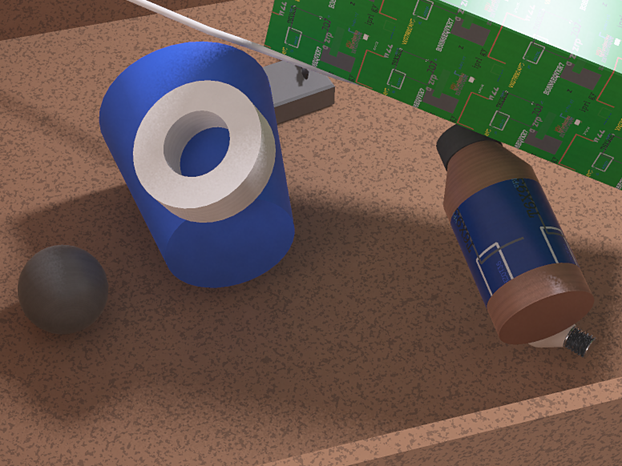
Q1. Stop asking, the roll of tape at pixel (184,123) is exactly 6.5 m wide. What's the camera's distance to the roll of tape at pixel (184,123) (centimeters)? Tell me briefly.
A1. Around 63.7 cm.

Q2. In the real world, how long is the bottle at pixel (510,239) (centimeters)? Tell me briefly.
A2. I'd put the bottle at pixel (510,239) at 10.9 cm.

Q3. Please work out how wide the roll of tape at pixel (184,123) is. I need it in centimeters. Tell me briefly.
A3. It looks closer to 6.5 cm, so I'd double-check that 6.5 m.

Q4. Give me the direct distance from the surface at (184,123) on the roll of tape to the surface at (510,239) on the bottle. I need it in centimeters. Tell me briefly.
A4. Roughly 15.7 cm.

